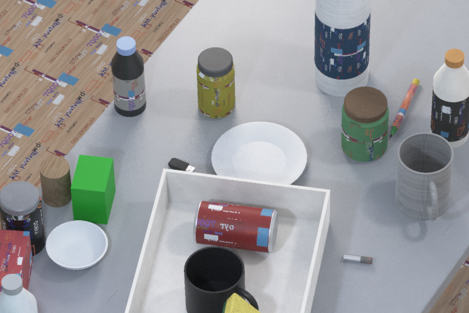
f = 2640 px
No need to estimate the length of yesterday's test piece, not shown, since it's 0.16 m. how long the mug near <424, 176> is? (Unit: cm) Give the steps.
Depth ≈ 406.7 cm
Edges: (421, 220), (426, 132)
Size in the image = √((426 − 421)² + (220 − 132)²) = 88 px
True size = depth × size in the image ÷ focal length = 406.7 × 88 ÷ 2640 = 13.6 cm
